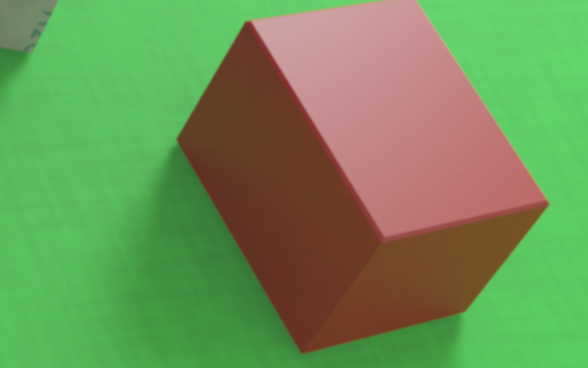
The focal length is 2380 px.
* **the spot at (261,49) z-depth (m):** 0.517
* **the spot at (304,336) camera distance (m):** 0.522
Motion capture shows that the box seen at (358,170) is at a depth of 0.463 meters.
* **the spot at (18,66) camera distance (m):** 0.5
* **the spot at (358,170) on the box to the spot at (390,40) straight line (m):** 0.039
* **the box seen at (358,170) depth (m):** 0.463
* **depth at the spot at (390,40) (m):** 0.491
